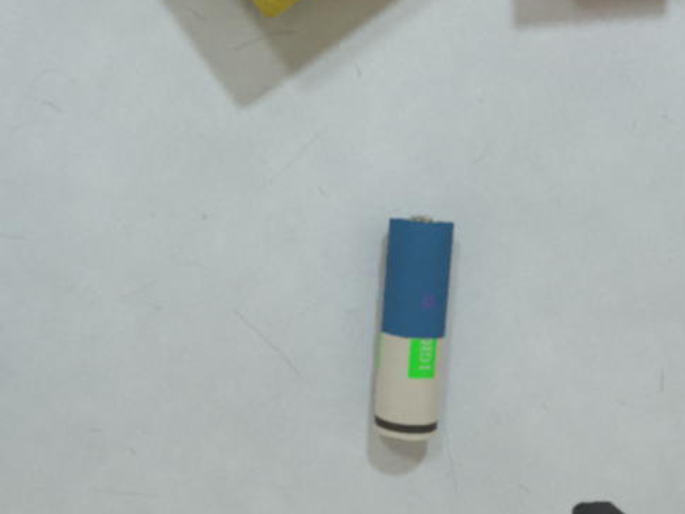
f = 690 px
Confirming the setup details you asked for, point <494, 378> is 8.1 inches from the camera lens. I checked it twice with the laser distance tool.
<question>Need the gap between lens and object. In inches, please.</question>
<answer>8.1 inches.</answer>
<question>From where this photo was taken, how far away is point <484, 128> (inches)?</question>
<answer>The depth is 7.9 inches.</answer>
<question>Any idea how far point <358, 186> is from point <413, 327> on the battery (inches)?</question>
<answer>1.8 inches</answer>
